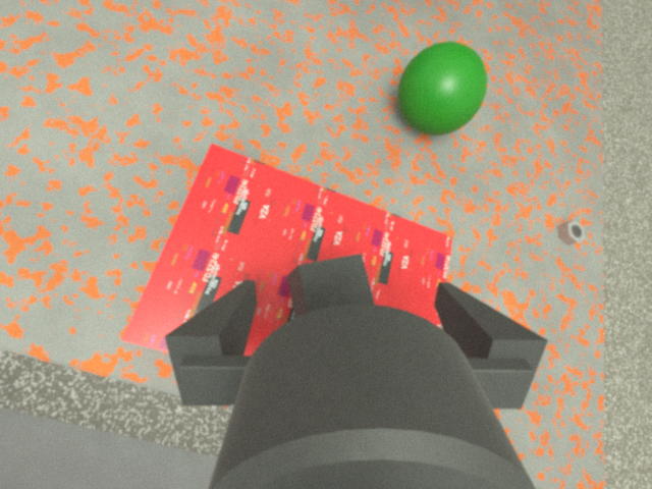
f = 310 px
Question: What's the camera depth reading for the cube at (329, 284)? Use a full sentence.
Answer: The cube at (329, 284) sits 164 mm from the camera.

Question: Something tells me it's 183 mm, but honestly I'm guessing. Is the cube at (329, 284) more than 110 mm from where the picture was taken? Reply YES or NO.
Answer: YES.

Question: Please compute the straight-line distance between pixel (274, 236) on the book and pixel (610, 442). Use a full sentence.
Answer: The direct distance between pixel (274, 236) on the book and pixel (610, 442) works out to 1533 mm.

